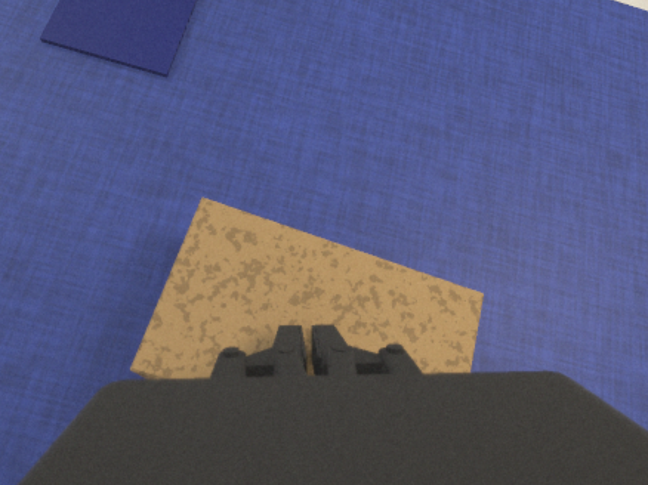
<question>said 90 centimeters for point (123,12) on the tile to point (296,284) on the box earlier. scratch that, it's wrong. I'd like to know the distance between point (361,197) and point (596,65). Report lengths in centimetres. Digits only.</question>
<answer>17.7</answer>
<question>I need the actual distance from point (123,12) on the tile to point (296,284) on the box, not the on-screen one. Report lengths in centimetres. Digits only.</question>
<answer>17.7</answer>
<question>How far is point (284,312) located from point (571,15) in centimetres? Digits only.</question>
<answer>27.3</answer>
